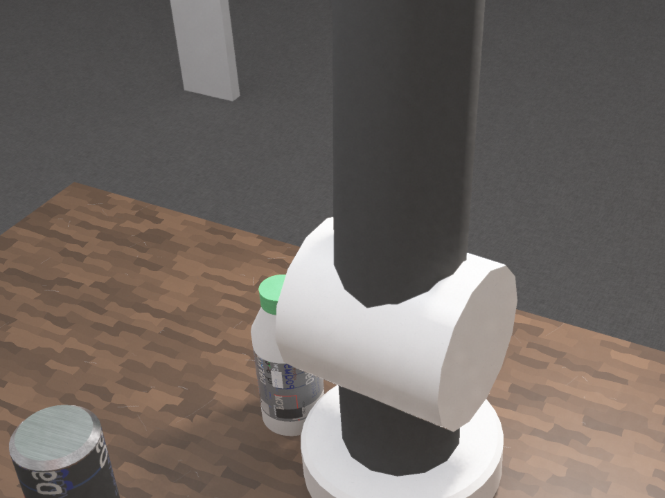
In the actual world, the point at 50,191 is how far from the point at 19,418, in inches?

75.4 inches

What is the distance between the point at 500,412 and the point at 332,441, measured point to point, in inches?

5.6 inches

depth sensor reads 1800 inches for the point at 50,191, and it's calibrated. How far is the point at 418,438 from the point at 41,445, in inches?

9.3 inches

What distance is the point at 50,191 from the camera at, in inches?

That 1800 inches doesn't fit this picture. I'd estimate 104.9 inches.

